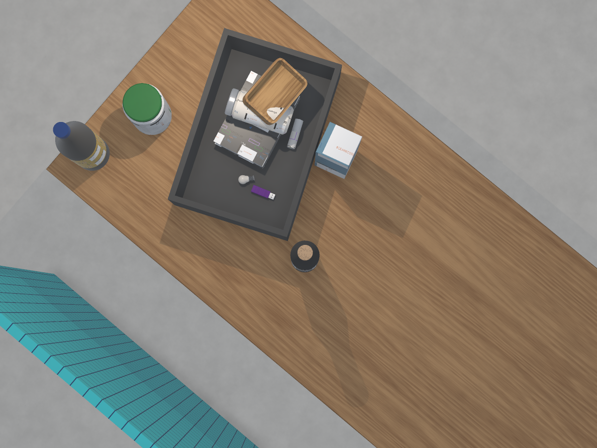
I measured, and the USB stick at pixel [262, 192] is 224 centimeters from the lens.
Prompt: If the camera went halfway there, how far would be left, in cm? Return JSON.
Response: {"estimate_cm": 112}

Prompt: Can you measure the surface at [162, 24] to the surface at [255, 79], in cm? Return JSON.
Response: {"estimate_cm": 100}

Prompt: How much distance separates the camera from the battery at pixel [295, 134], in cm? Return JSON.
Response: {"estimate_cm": 224}

